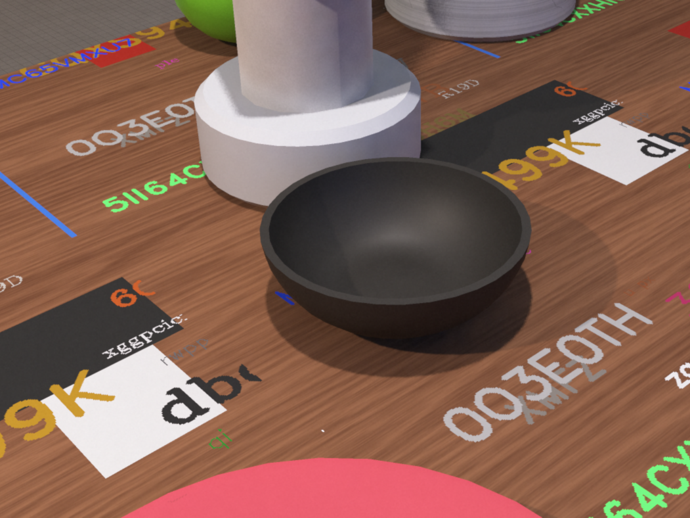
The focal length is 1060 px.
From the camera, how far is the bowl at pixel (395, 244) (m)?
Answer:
0.384 m, roughly.
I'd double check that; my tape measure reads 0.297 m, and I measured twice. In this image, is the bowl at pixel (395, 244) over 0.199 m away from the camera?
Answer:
Yes
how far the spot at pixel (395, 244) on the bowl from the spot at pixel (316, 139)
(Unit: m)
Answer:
Straight line: 0.038 m.
